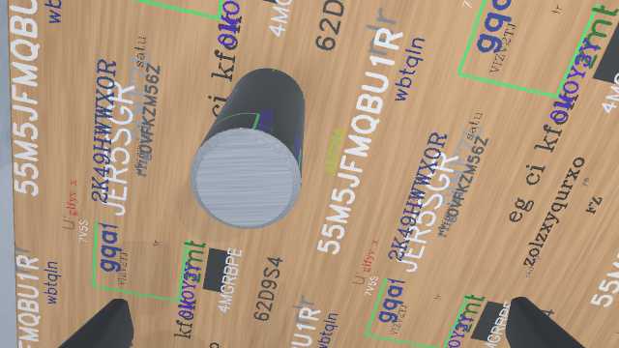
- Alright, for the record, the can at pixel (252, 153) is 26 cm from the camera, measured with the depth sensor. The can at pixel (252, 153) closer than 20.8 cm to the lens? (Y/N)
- N
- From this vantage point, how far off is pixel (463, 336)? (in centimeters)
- Pixel (463, 336) is at a depth of 51.2 cm.
